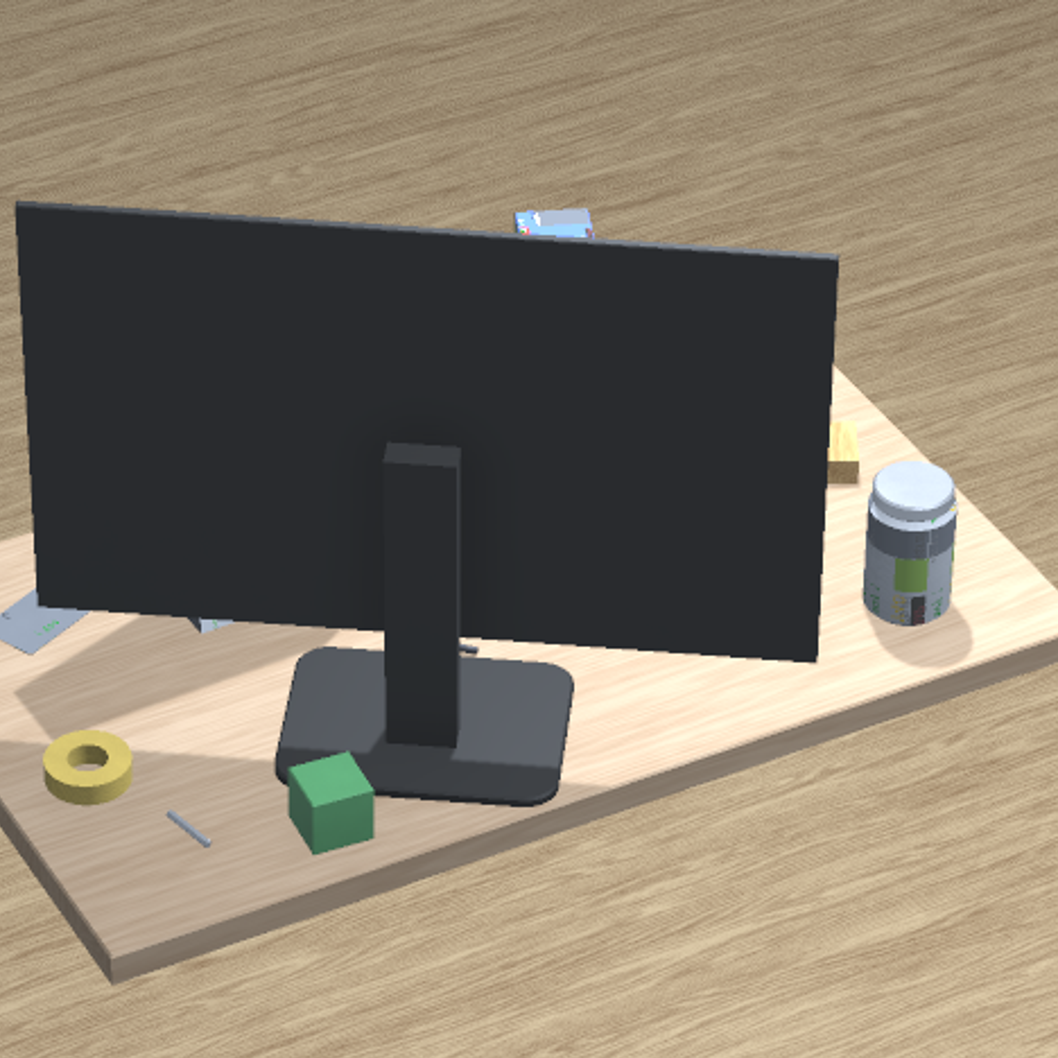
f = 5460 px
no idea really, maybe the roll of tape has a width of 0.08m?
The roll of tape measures 0.07m across.
